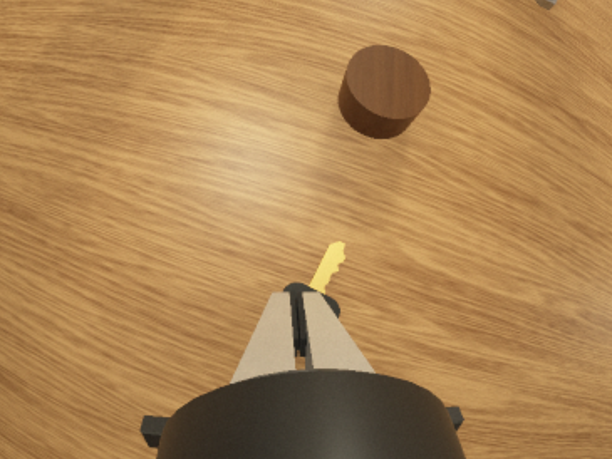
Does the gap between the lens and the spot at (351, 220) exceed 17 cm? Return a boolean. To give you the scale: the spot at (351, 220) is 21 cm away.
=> True
